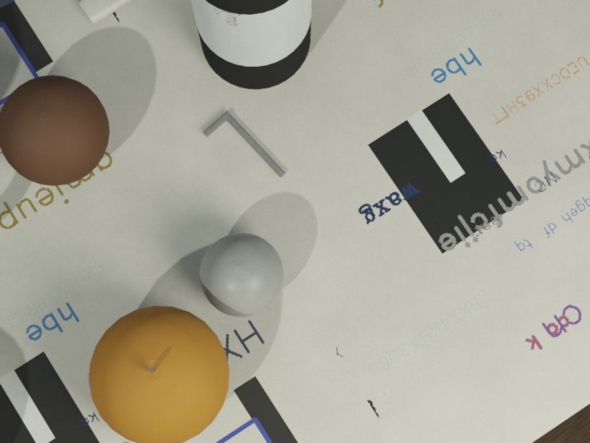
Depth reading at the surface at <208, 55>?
68.5 cm
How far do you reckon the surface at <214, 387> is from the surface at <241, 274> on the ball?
5.7 cm
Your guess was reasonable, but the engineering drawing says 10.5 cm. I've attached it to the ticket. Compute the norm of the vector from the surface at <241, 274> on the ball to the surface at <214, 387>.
10.5 cm
